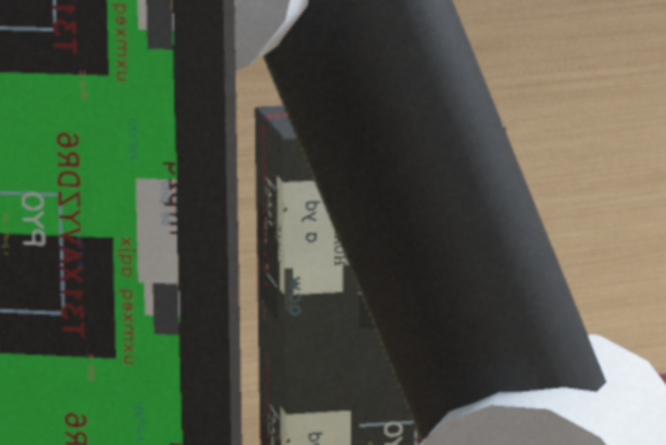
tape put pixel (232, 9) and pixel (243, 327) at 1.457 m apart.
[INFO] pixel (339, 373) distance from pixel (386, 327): 0.614 m
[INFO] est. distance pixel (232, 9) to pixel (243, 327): 1.457 m
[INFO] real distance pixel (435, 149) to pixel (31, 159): 0.413 m
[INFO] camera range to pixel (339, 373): 1.852 m
